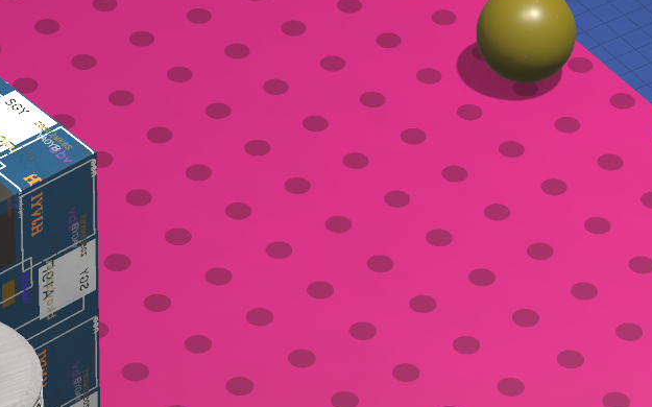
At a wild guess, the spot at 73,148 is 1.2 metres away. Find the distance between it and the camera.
about 1.59 metres
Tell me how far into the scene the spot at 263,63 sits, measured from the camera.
about 1.86 metres
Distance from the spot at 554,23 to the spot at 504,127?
about 0.05 metres
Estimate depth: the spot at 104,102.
about 1.84 metres
